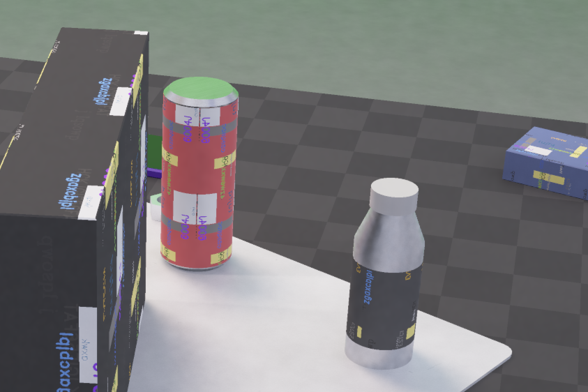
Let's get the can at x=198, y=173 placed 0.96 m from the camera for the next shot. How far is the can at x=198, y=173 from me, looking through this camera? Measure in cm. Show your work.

Actual size: about 5.2 cm
Opposite edges: (162, 173), (234, 175)
Apparent size = sqrt((234 - 162)^2 + (175 - 173)^2) = 72 px
Focal length: about 1530 px
Distance from the camera = focal length * actual size / apparent size = 1530 * 5.2 / 72 = 110.5 cm
